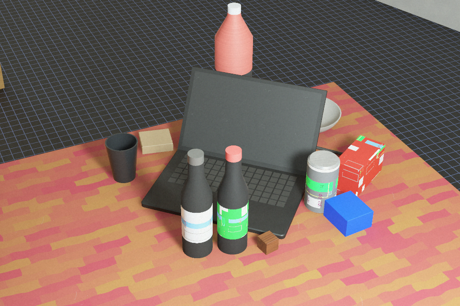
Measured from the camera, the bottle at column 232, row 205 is 148 centimetres away.
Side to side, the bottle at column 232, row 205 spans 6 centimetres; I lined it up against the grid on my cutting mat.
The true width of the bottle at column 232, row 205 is 6 centimetres.
